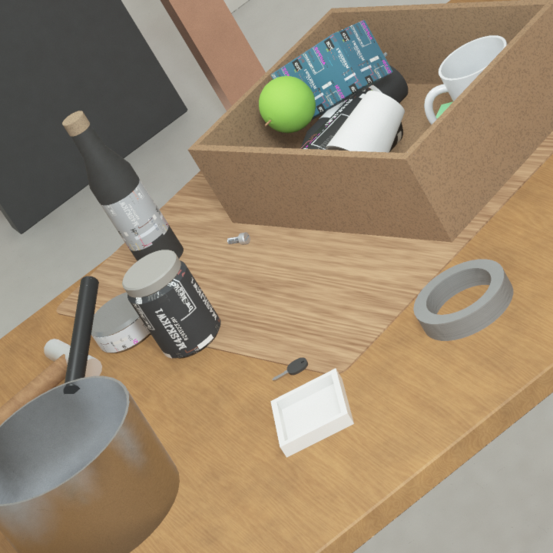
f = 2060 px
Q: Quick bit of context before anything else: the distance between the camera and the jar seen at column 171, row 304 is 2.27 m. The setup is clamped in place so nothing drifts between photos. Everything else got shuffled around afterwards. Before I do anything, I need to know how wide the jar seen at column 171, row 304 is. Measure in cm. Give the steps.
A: Distance ≈ 227.0 cm (your figure)
Edges: (144, 322), (199, 286)
Apparent span = √((199 − 144)² + (322 − 286)²) = 66 px
Real span = distance × apparent span / focal length = 227.0 × 66 / 2060 = 7.3 cm
